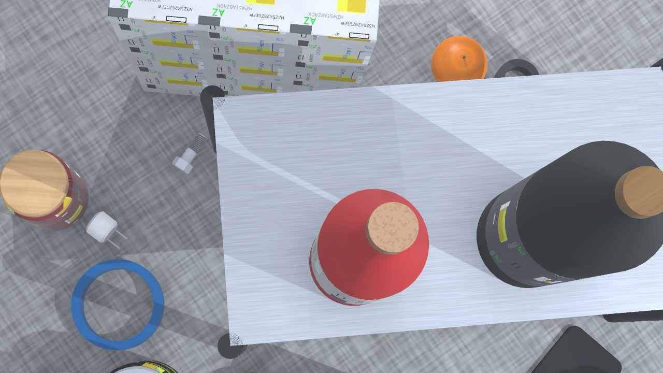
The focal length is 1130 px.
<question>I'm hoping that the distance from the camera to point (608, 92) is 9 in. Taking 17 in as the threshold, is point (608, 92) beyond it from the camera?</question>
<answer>Yes</answer>
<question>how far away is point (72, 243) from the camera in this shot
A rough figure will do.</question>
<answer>I'd estimate 47 in.</answer>
